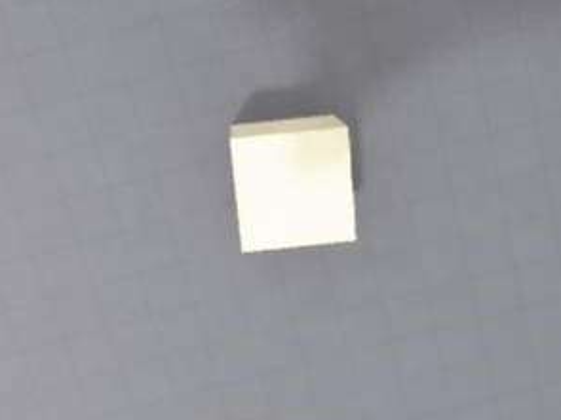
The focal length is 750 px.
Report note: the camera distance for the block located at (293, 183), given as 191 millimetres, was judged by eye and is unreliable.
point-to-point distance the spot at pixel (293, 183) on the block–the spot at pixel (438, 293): 74 millimetres
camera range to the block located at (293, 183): 206 millimetres
